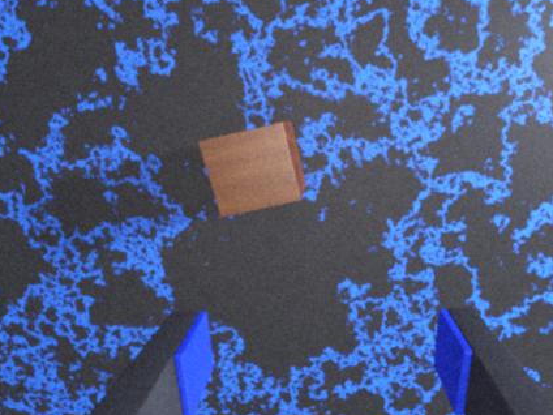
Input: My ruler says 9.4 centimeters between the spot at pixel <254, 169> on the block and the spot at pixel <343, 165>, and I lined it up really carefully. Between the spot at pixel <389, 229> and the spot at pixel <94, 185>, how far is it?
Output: 25.9 centimeters
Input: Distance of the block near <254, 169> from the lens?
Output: 26.5 centimeters
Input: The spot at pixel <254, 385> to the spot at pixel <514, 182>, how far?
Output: 31.2 centimeters
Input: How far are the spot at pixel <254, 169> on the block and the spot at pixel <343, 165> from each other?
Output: 9.4 centimeters
